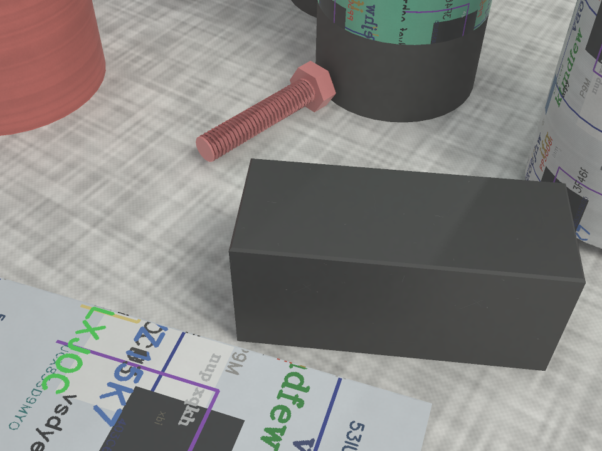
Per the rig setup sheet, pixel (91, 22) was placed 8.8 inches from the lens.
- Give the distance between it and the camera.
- 8.8 inches
